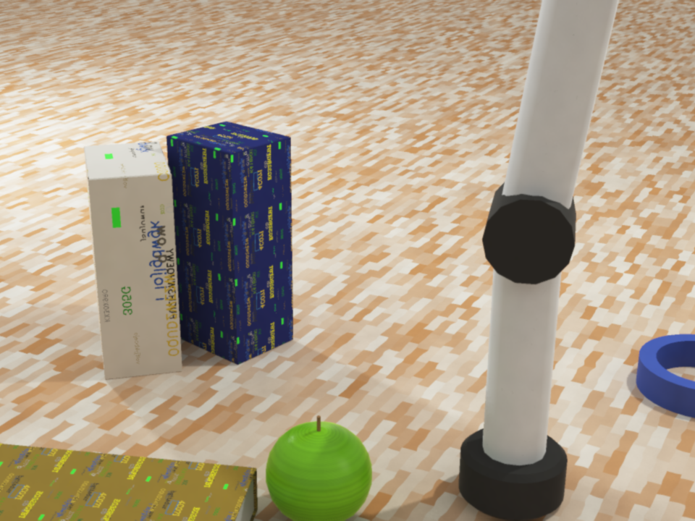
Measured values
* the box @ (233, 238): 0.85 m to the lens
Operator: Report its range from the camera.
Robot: 0.85 m
